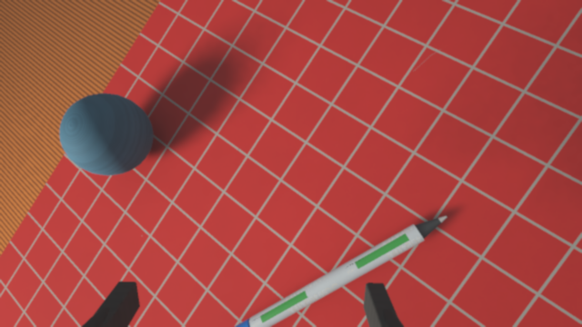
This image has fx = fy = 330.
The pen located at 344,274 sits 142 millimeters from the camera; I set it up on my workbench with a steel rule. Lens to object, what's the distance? 142 millimeters.
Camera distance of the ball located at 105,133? About 154 millimeters.
